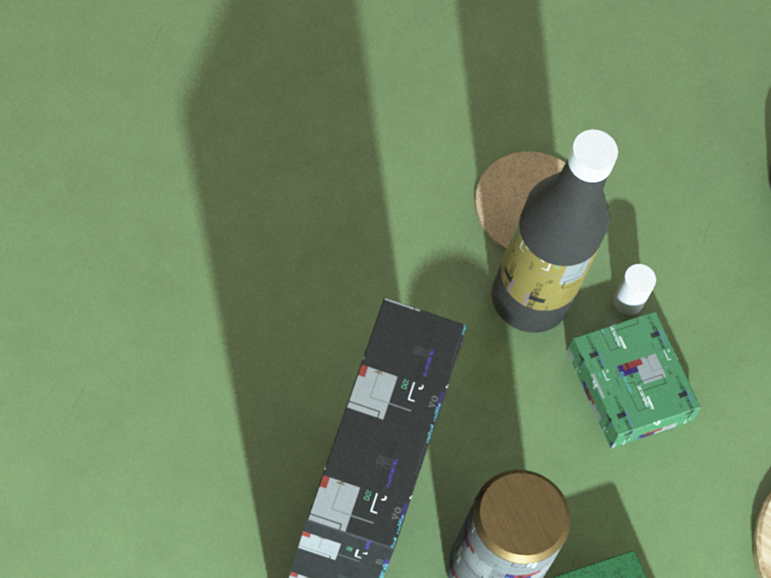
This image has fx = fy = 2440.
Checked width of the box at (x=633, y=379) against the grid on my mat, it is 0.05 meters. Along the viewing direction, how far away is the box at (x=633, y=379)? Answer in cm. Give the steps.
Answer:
Real size ~ 5.0 cm (given)
Edges: (588, 399), (677, 359)
Size in pixels = sqrt((677 - 588)**2 + (399 - 359)**2) = 98 px
Depth = focal length * real size / size in pixels = 2440 * 5.0 / 98 = 124.5 cm
